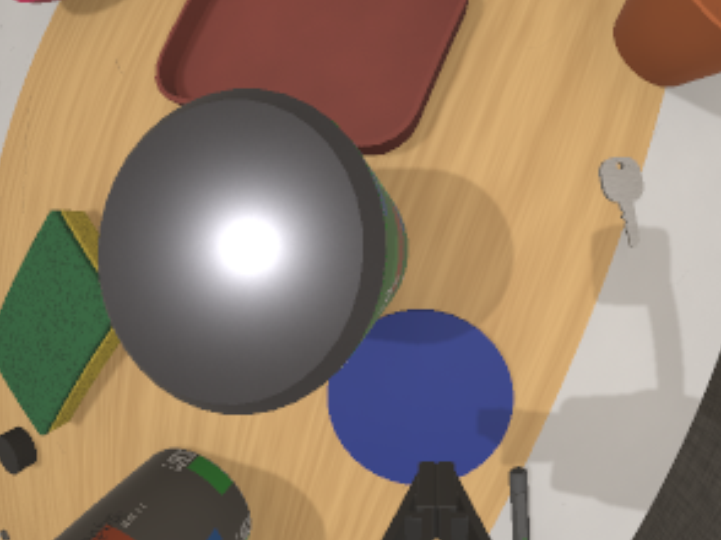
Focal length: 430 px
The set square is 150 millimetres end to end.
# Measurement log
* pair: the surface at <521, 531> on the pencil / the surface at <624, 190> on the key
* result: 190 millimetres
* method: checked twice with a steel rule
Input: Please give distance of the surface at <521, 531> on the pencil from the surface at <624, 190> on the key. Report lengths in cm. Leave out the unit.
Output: 19
